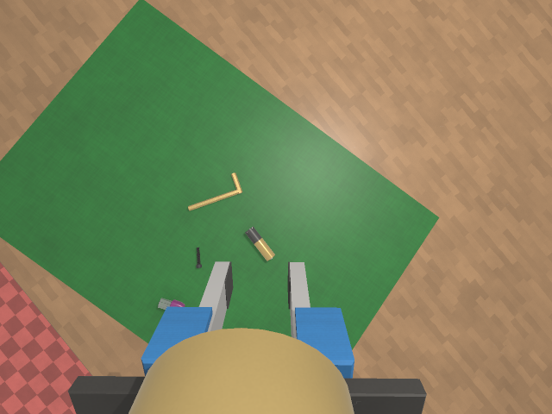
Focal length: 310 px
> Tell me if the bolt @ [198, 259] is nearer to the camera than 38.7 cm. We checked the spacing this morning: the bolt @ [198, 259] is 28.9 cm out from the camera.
yes
